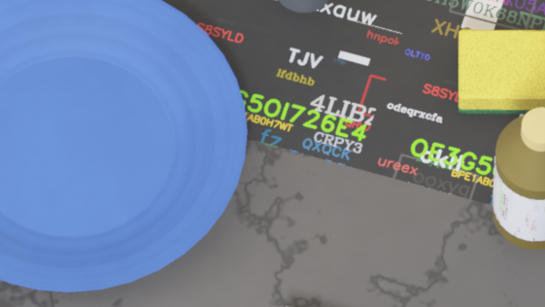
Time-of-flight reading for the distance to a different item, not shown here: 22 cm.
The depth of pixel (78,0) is 472 cm.
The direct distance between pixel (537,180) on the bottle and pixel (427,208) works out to 14 cm.
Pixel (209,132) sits 467 cm from the camera.
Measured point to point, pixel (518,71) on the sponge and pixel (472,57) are 4 cm apart.
